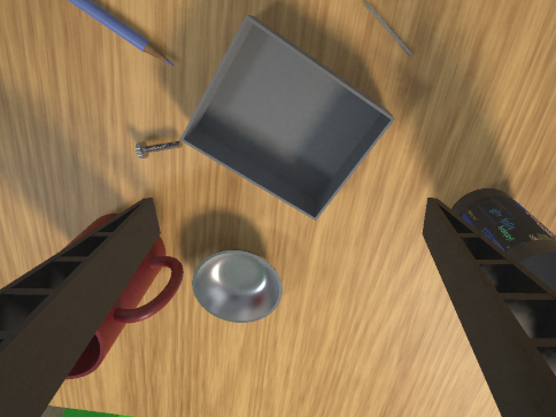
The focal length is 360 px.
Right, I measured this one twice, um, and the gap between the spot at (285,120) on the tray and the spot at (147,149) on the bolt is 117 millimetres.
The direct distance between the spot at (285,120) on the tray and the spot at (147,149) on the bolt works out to 117 millimetres.
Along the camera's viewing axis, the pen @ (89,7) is 256 millimetres out.
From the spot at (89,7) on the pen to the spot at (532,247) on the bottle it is 345 millimetres.
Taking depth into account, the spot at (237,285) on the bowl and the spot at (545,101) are 315 millimetres apart.
